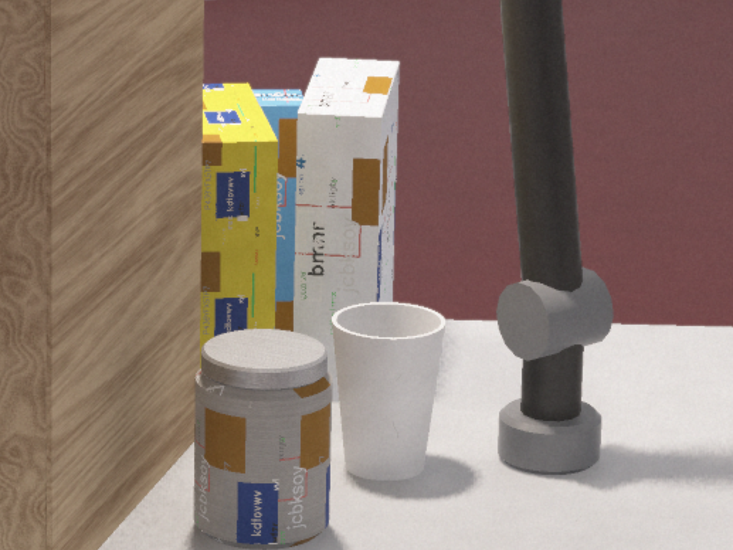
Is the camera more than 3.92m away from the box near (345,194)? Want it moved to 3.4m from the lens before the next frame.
No
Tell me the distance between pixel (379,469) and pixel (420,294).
2.42m
